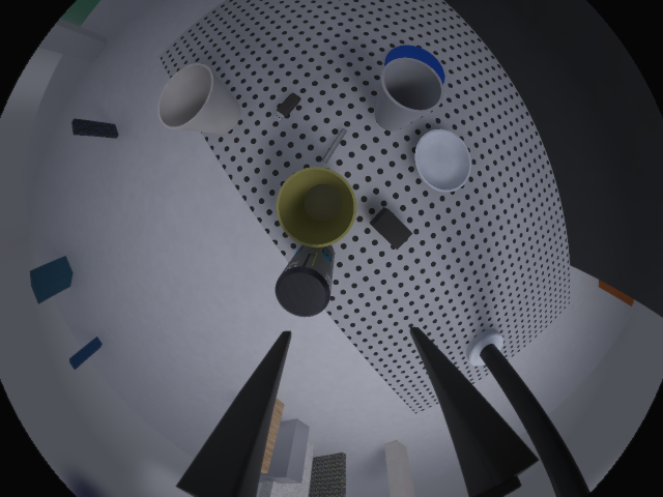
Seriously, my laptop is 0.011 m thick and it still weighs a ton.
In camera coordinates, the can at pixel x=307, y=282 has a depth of 0.196 m.
